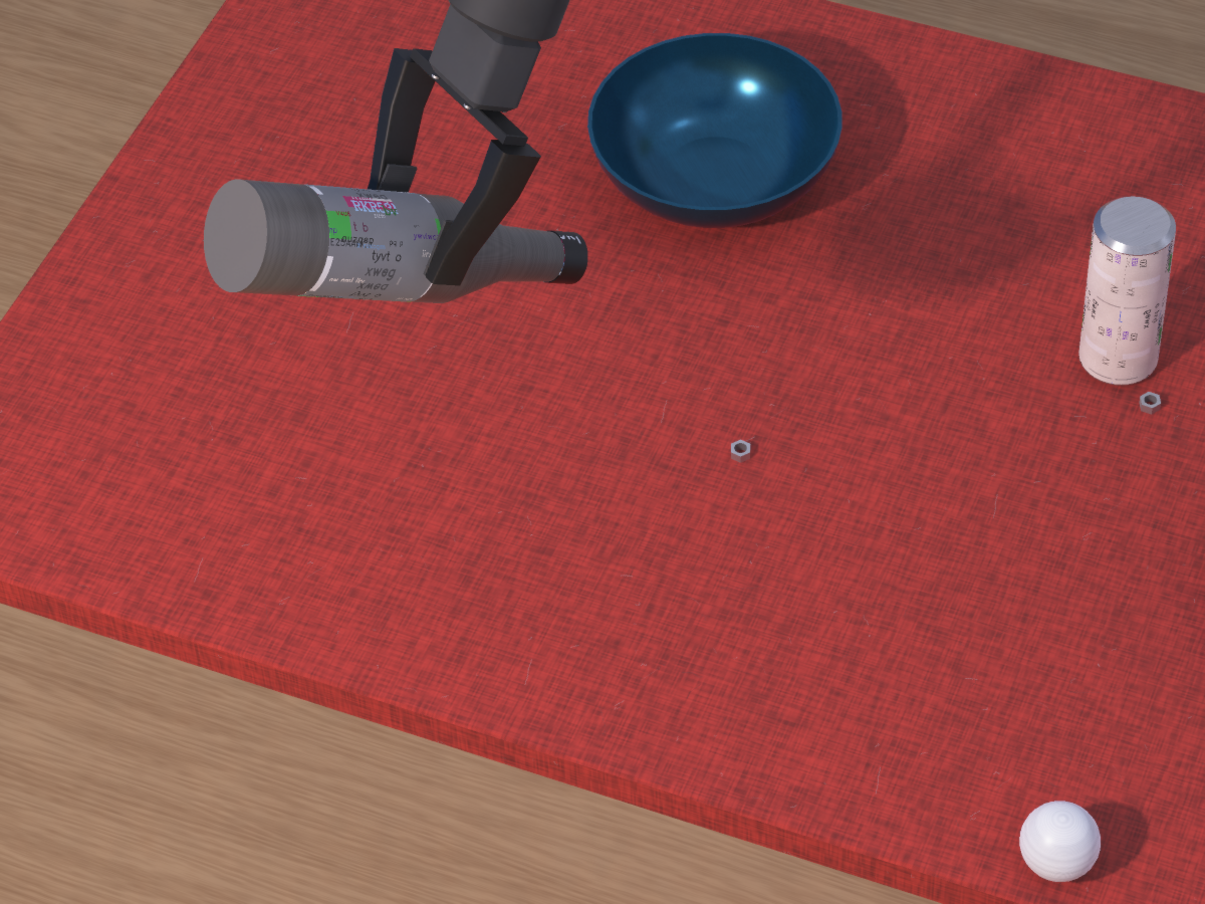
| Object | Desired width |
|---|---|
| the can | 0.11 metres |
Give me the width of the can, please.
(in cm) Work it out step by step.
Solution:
Distance ≈ 220.2 cm
Endpoints: (1087, 286), (1166, 295)
Size in the image = √((1166 − 1087)² + (295 − 286)²) = 80 px
Focal length ≈ 3360 px
Physical size = distance × size in the image / focal length = 220.2 × 80 / 3360 = 5.2 cm
